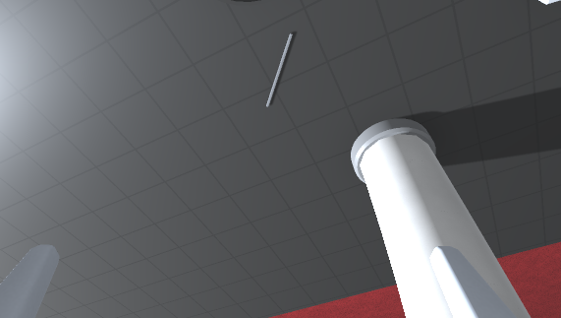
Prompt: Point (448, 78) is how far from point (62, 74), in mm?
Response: around 391 mm

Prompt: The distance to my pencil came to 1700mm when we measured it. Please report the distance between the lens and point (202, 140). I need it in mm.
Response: around 428 mm

